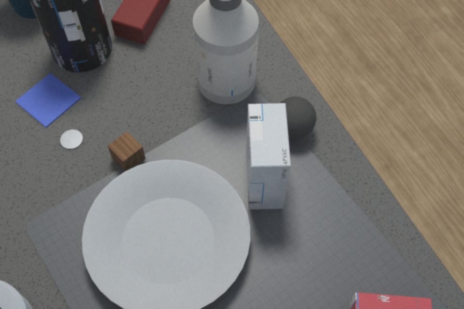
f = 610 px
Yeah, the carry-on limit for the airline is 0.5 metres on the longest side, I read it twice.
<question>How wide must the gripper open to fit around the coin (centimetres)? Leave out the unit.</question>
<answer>2.3</answer>
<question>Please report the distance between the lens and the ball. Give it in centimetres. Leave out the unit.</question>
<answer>58.7</answer>
